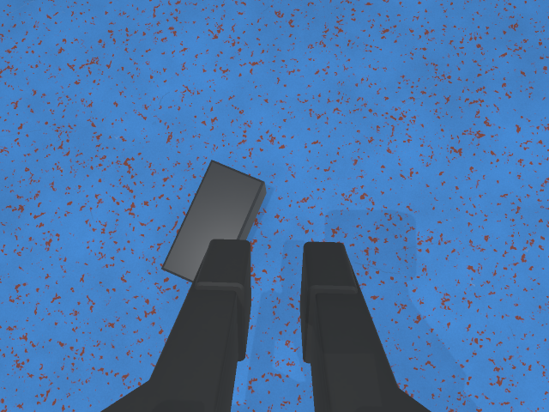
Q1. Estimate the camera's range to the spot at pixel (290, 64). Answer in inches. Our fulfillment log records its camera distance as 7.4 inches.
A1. Using the given value, 7.4 inches.

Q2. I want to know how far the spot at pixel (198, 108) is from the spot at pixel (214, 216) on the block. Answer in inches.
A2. It comes to 2.6 inches.

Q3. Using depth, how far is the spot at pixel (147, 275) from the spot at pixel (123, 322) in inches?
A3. I get 0.9 inches.

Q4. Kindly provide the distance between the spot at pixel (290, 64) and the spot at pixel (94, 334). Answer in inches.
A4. It comes to 6.3 inches.

